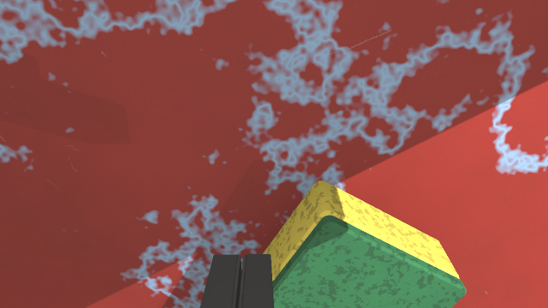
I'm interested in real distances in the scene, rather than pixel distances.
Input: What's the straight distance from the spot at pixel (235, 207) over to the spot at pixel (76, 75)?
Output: around 7.9 cm
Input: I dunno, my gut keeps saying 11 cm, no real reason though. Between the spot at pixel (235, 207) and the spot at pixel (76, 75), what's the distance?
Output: around 7.9 cm
